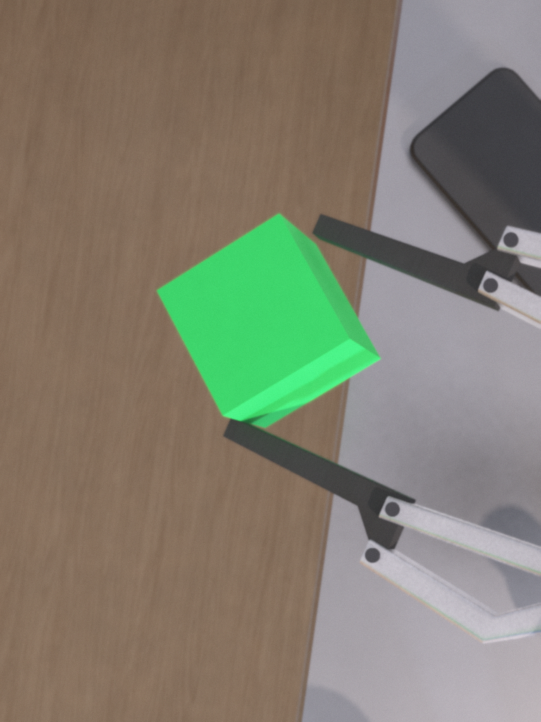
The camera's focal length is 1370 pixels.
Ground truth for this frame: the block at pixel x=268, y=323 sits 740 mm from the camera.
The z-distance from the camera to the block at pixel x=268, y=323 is 740 mm.
